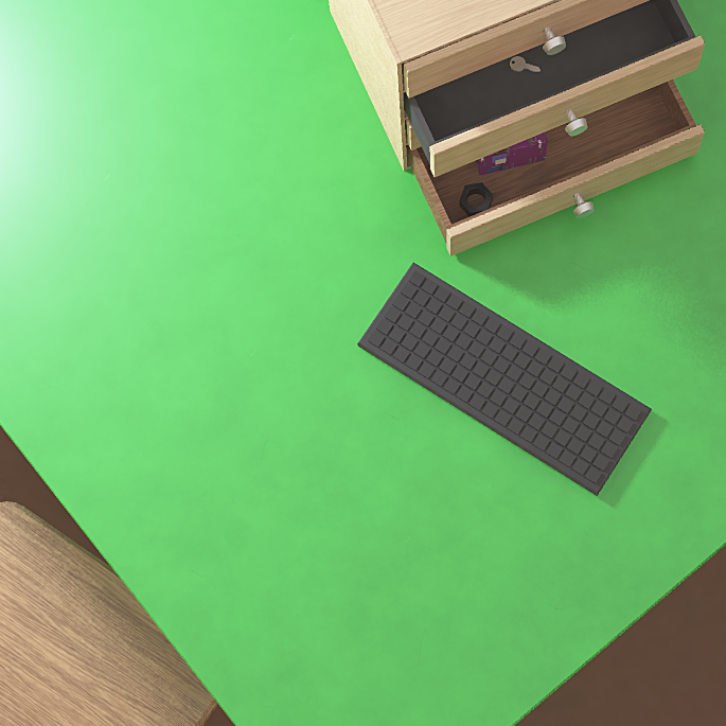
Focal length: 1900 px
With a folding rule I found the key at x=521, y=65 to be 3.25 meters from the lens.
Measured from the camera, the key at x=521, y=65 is 3.25 meters away.
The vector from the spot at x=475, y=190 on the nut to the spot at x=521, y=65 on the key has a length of 0.28 meters.
